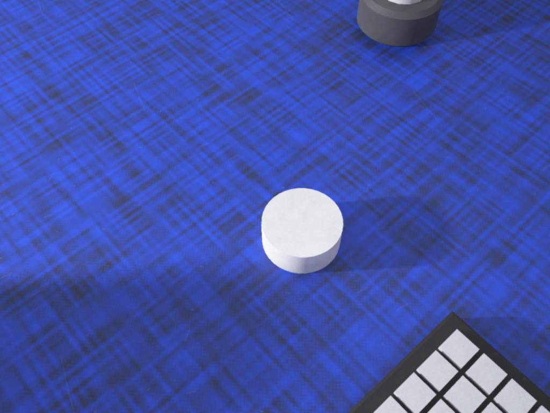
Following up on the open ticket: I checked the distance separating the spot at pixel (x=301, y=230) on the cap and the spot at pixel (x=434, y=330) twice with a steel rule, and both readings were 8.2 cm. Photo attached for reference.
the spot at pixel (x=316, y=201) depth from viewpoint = 29.9 cm.
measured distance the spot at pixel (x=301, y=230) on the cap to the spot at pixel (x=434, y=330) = 8.2 cm.
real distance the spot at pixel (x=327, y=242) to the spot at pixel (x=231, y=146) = 9.8 cm.
